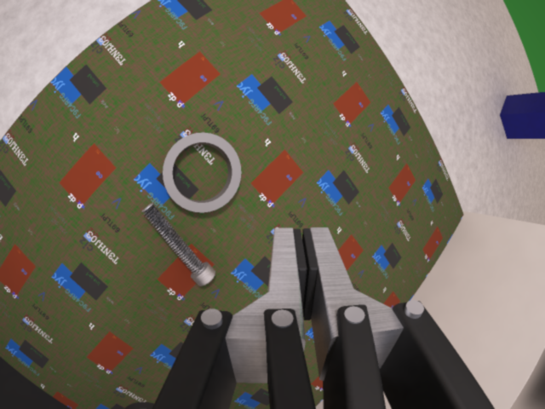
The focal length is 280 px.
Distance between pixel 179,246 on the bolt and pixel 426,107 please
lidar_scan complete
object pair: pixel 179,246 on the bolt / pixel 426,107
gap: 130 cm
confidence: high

130 cm

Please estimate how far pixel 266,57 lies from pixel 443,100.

131.8 cm

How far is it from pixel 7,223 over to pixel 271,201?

30.3 cm

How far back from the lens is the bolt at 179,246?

25.8 cm

